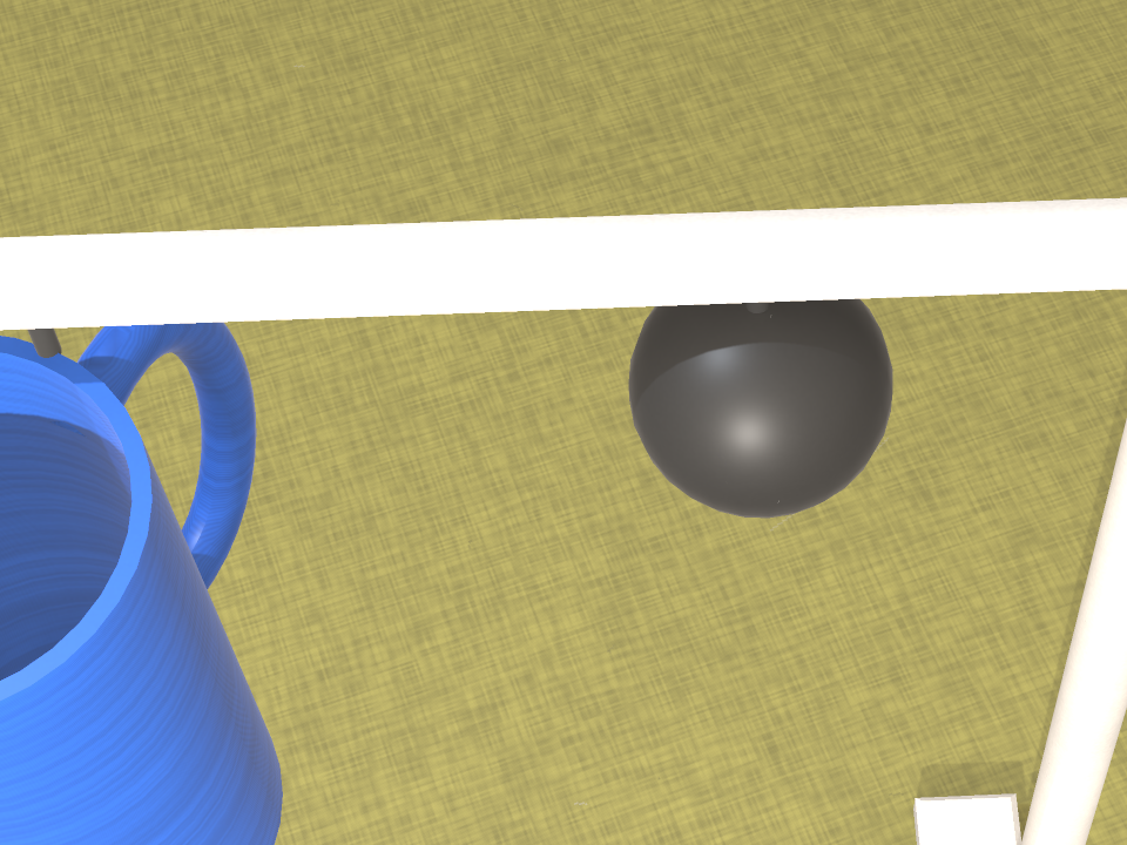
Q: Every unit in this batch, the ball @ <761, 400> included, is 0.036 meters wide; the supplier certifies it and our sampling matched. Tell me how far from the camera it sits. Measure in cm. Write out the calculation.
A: Real span = 3.6 cm (from the question)
Edge pixels: (632, 415), (890, 405)
Apparent span = √((890 - 632)² + (415 - 405)²) = 258 px
Focal length ≈ 2460 px
Distance from the camera = focal length × real span / apparent span = 2460 × 3.6 / 258 = 34.3 cm
